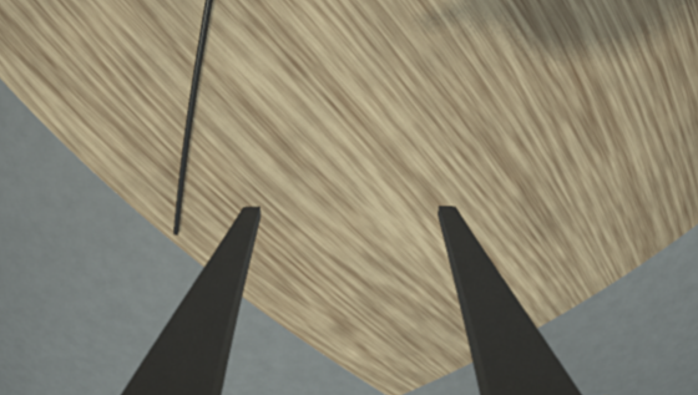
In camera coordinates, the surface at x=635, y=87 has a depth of 33.2 centimetres.
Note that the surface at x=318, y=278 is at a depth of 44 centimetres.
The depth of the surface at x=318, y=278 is 44 centimetres.
